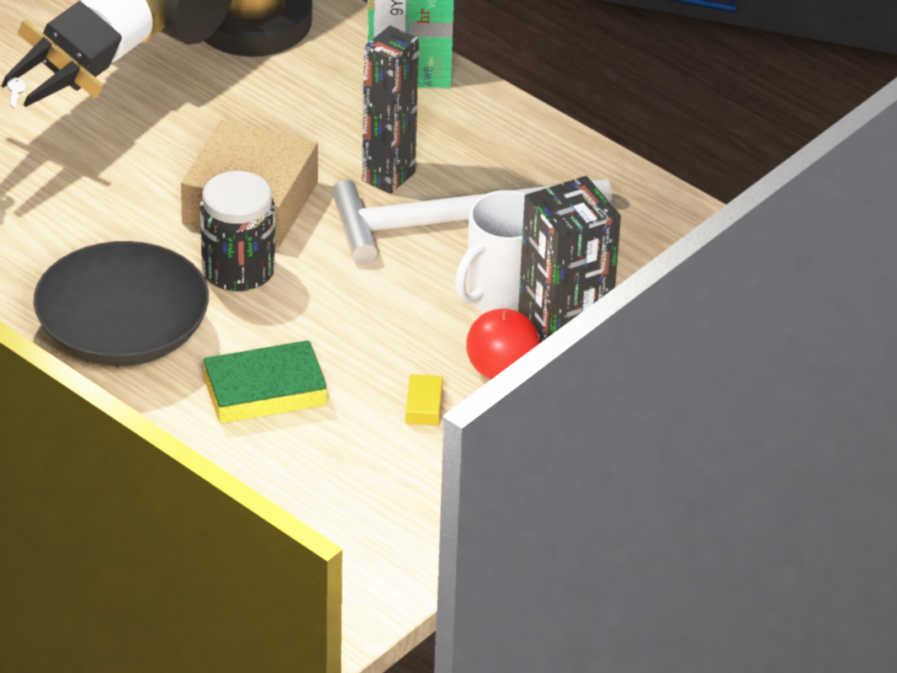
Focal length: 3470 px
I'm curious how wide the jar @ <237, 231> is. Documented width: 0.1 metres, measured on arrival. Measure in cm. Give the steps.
True size = 10.0 cm (given)
Answer: 10.0 cm
